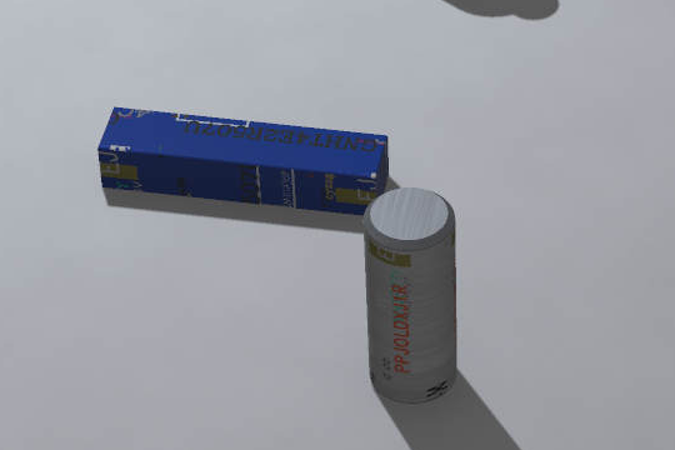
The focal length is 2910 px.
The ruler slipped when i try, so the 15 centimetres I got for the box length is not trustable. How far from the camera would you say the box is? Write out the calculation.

Physical size ≈ 18.7 cm
Endpoints: (99, 146), (387, 176)
Size in pixels = √((387 - 99)² + (176 - 146)²) = 290 px
Depth = focal length · physical size / size in pixels = 2910 · 18.7 / 290 = 187.6 cm
